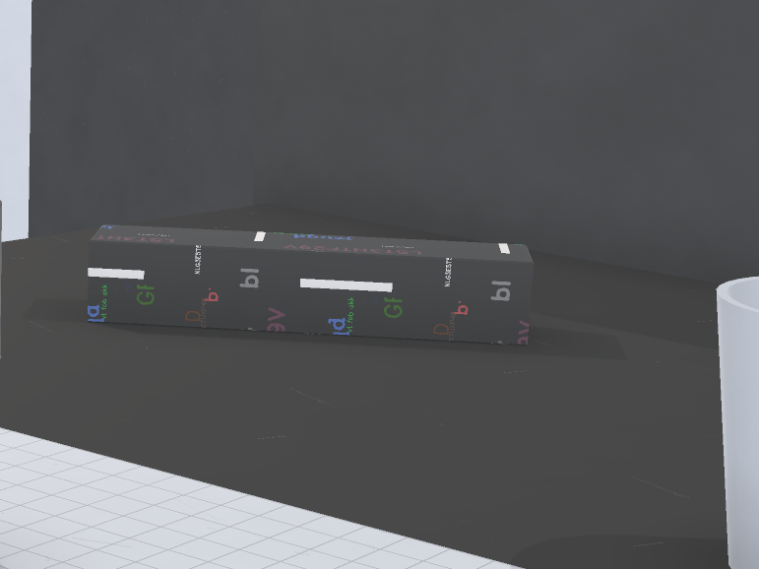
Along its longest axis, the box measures 19.7cm.
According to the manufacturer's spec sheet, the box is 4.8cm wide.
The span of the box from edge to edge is 4.8cm.
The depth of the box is 92.3cm.
